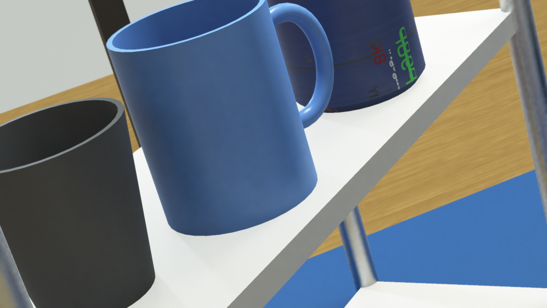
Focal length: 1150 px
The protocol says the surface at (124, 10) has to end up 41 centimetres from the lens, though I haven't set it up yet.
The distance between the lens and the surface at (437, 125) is 361.7 centimetres.
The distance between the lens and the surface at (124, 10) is 383.9 centimetres.
